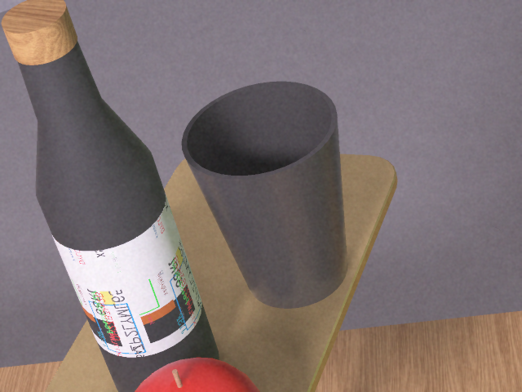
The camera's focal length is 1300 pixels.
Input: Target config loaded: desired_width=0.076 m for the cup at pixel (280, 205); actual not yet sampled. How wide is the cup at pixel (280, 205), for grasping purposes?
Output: My estimate is 0.074 m.
